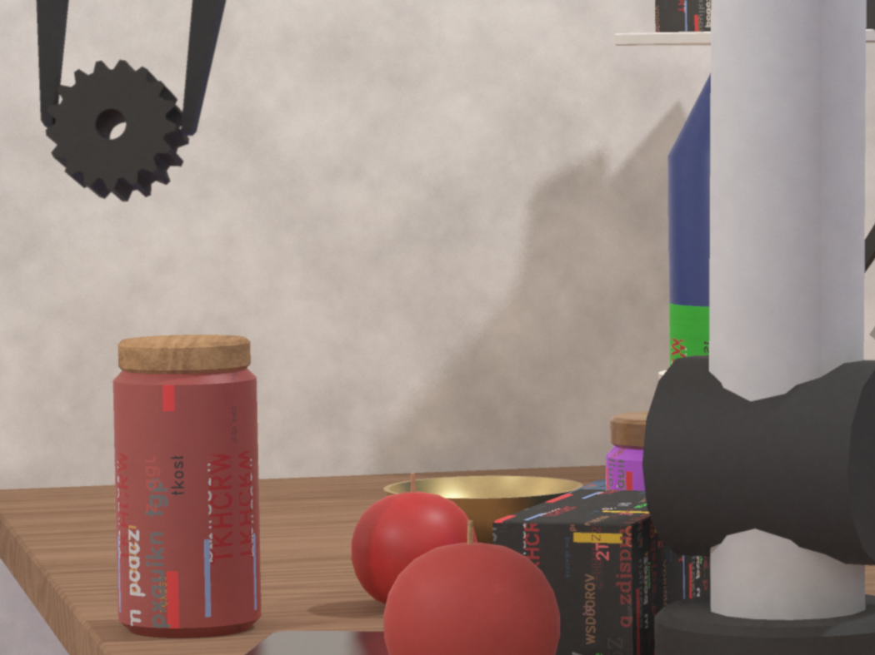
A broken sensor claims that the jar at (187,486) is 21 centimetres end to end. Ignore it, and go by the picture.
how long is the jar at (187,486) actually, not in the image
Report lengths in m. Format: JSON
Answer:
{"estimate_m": 0.15}
